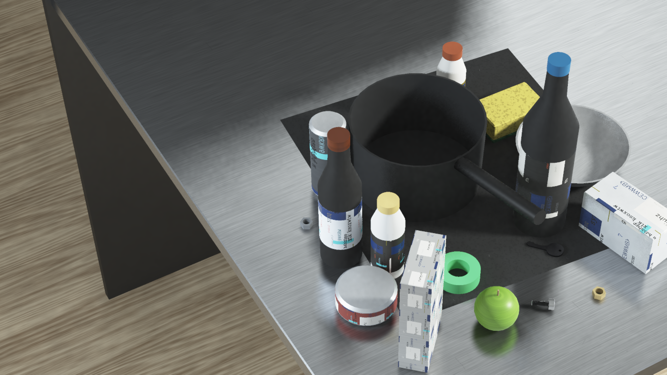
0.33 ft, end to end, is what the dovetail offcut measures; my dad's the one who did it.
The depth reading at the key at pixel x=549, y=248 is 6.3 ft.
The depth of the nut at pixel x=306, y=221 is 6.5 ft.
